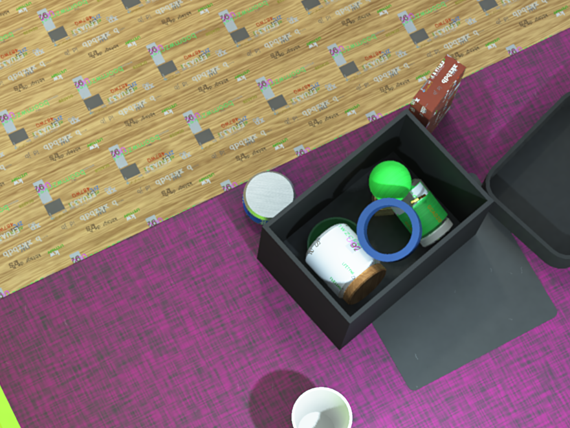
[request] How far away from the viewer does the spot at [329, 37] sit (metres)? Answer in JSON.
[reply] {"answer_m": 3.93}
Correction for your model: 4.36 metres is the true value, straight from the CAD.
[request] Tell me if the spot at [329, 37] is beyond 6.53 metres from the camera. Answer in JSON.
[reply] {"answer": false}
